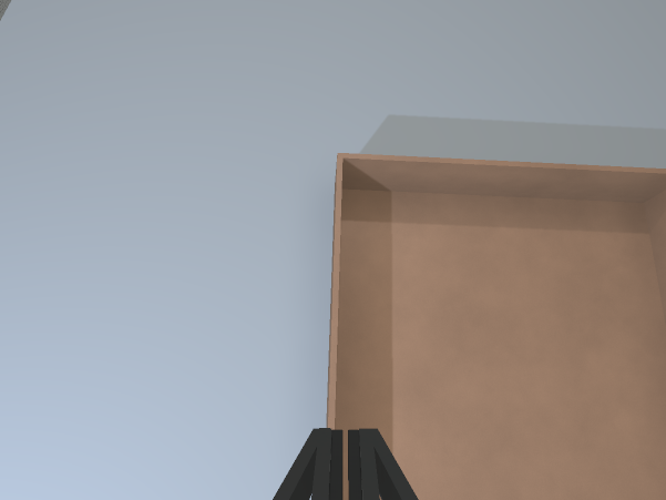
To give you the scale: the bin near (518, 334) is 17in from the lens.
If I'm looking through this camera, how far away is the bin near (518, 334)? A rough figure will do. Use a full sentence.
The camera is separated from the bin near (518, 334) by 17in.

